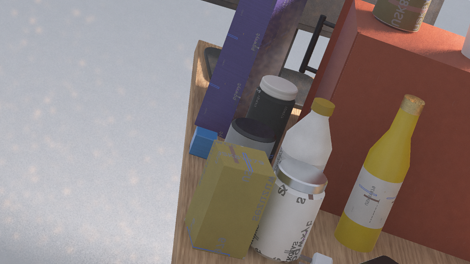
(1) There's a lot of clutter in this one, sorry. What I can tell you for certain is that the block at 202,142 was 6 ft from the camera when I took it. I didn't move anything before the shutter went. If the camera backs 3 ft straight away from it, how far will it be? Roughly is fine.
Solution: 9 ft
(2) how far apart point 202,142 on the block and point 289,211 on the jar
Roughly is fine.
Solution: 1 ft
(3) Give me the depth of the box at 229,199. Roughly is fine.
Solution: 5 ft
